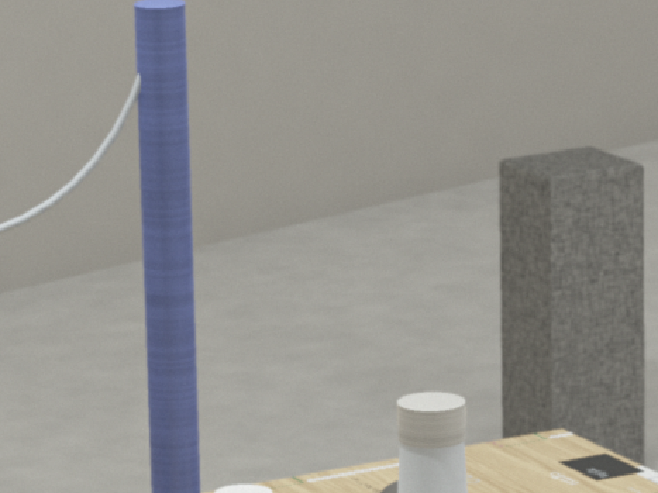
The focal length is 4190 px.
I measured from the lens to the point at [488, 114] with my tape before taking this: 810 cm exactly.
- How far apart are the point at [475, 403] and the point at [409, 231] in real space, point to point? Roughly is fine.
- ~114 cm
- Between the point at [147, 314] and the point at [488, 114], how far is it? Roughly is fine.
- ~553 cm
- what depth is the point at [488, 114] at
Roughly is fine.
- 810 cm
